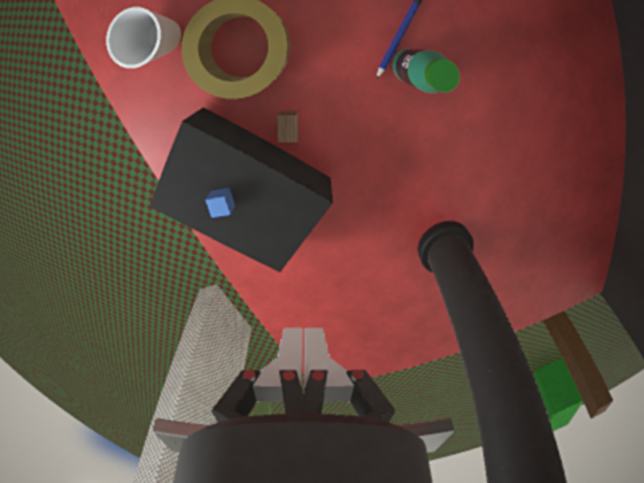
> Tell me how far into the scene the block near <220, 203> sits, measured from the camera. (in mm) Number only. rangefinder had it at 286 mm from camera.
286
